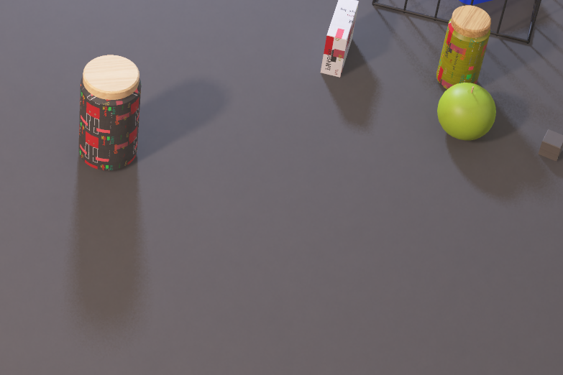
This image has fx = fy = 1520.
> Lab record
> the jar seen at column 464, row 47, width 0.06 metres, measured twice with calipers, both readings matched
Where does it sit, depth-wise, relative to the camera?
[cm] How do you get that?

Physical size ≈ 6.0 cm, as given
Edges: (443, 43), (484, 53)
Apparent size = sqrt((484 - 443)^2 + (53 - 43)^2) = 42 px
Depth = focal length * physical size / apparent size = 1520 * 6.0 / 42 = 217.1 cm
